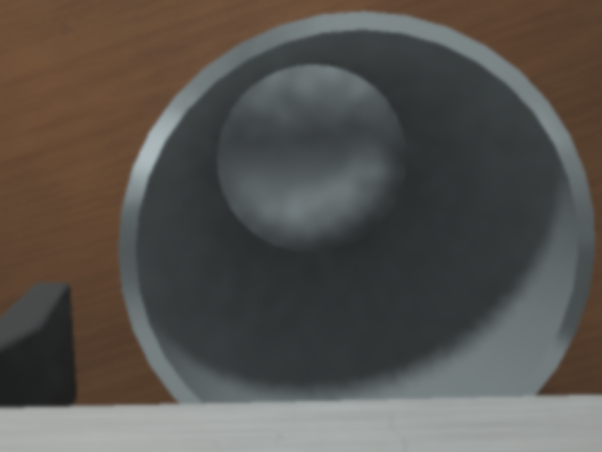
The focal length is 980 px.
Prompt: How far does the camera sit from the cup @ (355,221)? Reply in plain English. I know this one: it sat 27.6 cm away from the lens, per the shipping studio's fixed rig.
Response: From what you told me, 27.6 cm.

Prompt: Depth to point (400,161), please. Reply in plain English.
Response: Depth: 27.3 cm.

